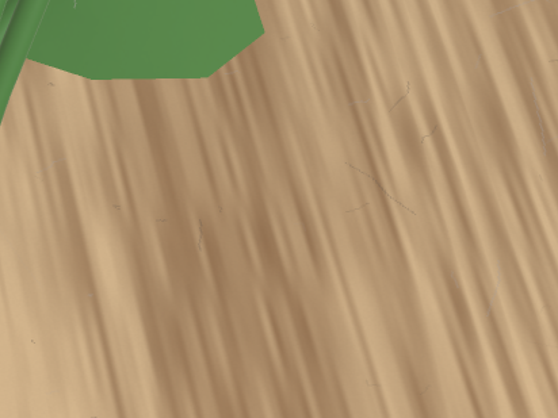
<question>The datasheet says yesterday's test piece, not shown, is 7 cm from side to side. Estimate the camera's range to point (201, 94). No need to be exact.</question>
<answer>~85 cm</answer>
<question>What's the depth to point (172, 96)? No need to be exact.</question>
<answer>~85 cm</answer>
